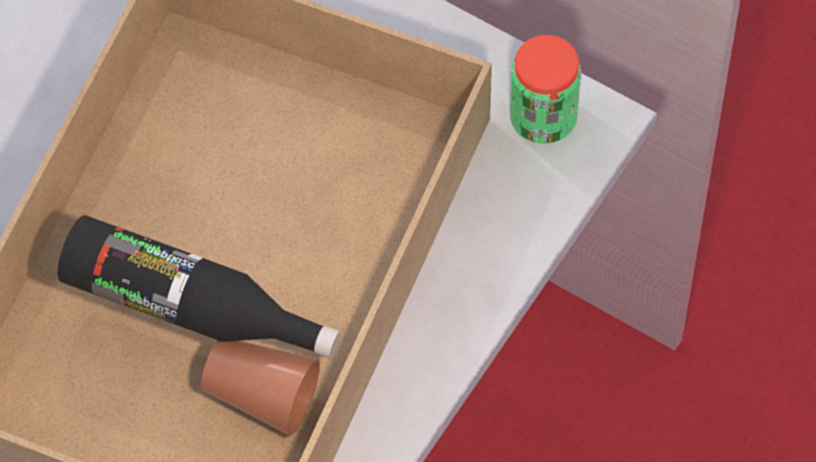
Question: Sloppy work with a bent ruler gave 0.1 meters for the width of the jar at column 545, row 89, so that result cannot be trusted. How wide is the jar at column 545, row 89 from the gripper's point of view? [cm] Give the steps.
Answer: Depth ≈ 309.7 cm
Endpoints: (511, 87), (579, 90)
Span in the image = √((579 − 511)² + (90 − 87)²) = 68 px
Focal length ≈ 2840 px
Physical span = depth × span in the image / focal length = 309.7 × 68 / 2840 = 7.4 cm
